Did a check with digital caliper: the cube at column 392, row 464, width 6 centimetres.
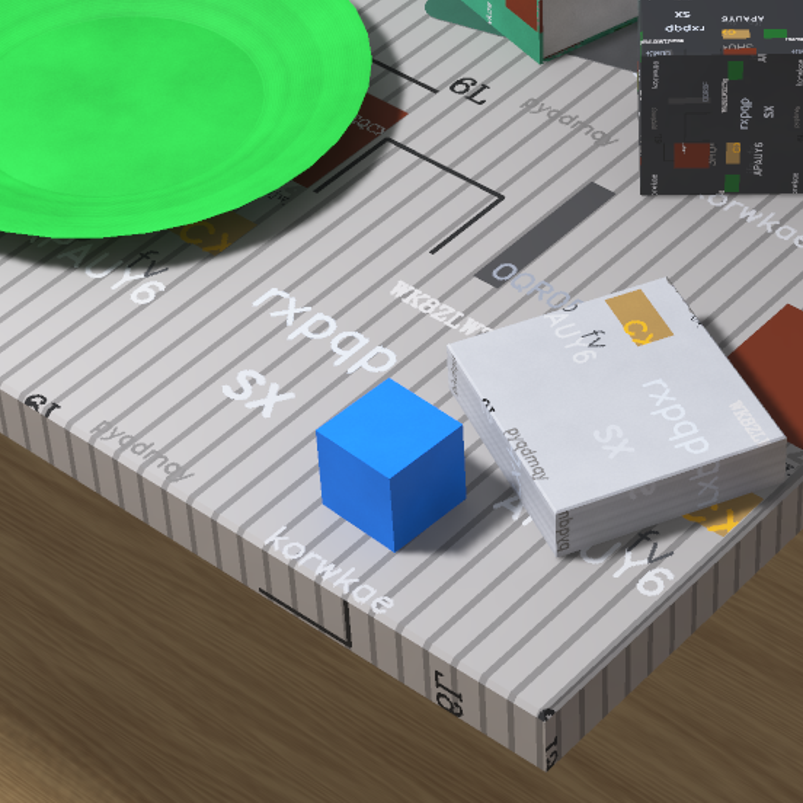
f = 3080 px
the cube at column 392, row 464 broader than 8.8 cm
no
